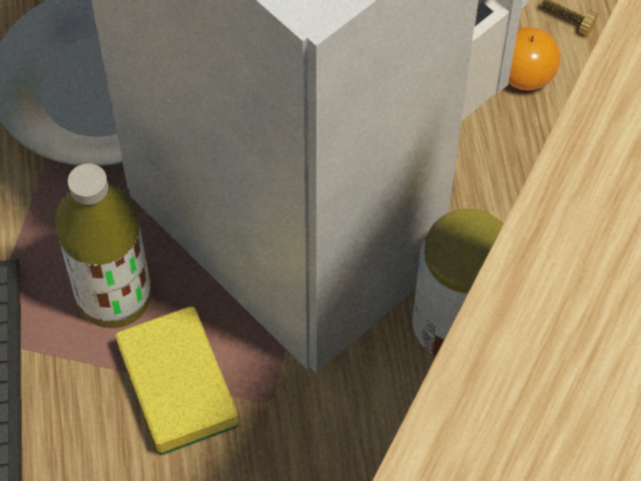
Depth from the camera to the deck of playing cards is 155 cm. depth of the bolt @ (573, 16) 162 cm.
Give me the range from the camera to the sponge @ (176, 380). 142 cm.
